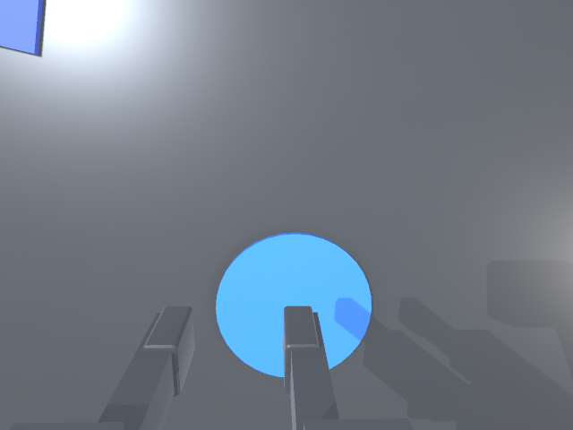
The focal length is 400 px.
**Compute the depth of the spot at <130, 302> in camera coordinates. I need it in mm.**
243

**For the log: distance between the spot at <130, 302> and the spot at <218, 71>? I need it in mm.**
146

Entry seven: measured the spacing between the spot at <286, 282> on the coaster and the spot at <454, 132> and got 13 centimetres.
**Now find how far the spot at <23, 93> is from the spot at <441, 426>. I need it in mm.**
329

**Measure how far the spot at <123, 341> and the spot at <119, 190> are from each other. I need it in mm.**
96

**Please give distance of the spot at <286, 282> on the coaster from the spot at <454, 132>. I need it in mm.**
130

